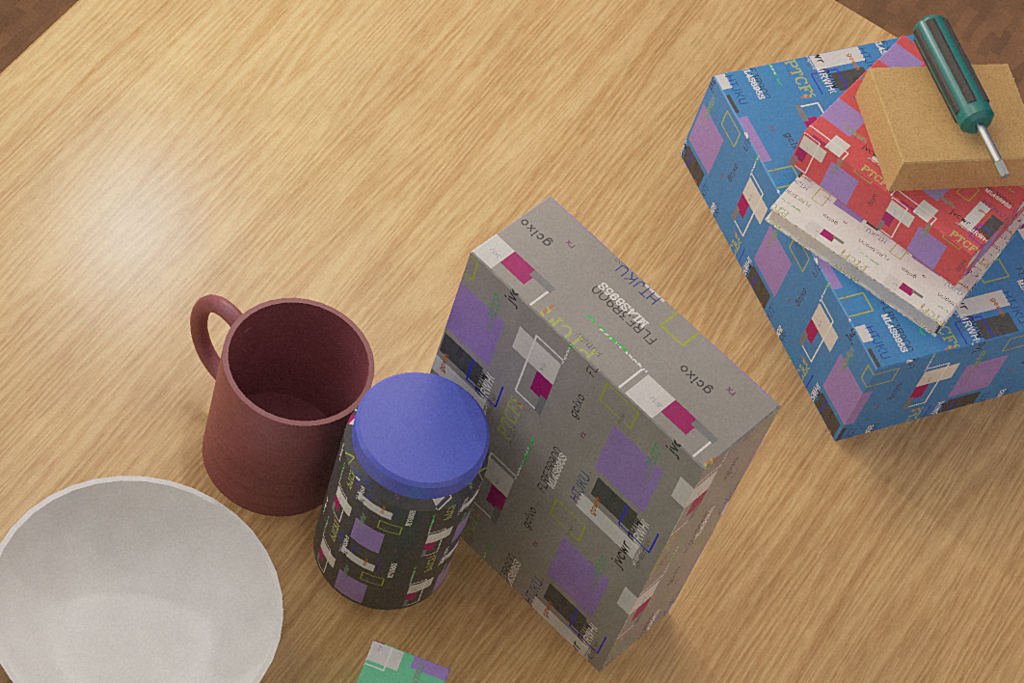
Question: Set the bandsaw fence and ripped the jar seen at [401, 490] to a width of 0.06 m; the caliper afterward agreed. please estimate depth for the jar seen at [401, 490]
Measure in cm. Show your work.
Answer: Real size ~ 6.0 cm (given)
Endpoints: (335, 465), (468, 516)
Size in pixels = sqrt((468 - 335)**2 + (516 - 465)**2) = 142 px
Focal length ~ 2630 px
Distance from the camera = focal length * real size / size in pixels = 2630 * 6.0 / 142 = 111.1 cm
